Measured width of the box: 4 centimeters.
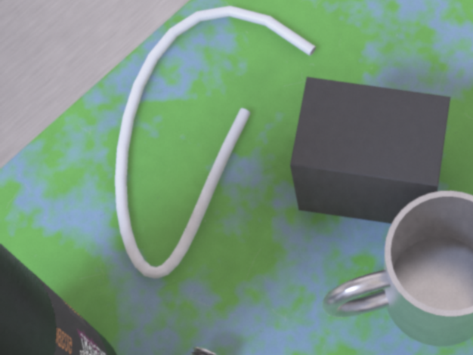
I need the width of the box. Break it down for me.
True size ≈ 4.0 cm (your figure)
No estimate is needed, so the answer is 4.0 cm.
